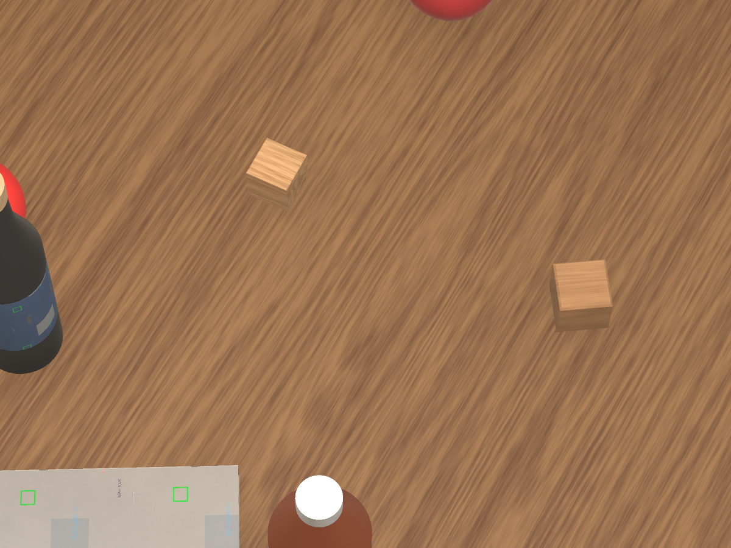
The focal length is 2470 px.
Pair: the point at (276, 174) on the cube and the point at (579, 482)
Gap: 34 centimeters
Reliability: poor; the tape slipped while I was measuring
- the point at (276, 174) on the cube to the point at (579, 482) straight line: 32 centimeters
